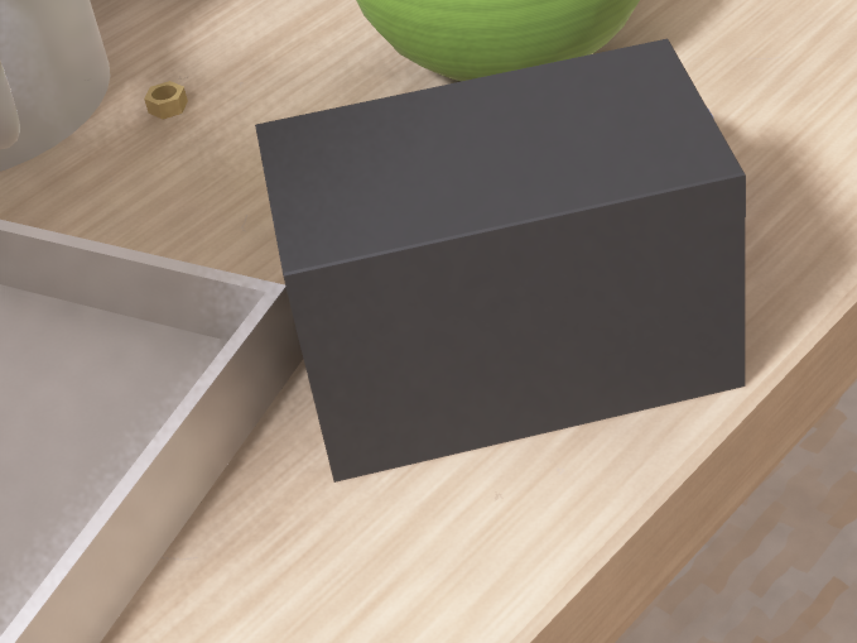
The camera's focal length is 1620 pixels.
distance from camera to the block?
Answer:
Roughly 30.3cm.
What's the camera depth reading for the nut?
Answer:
Roughly 43.4cm.
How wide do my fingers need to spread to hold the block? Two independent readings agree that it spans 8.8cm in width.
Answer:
8.8cm.
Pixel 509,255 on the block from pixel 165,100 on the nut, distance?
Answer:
Roughly 16.6cm.
